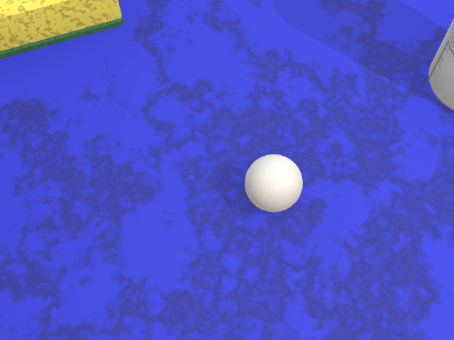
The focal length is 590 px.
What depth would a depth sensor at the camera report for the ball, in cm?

30.7cm

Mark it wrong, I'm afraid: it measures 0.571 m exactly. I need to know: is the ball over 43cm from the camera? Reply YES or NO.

YES

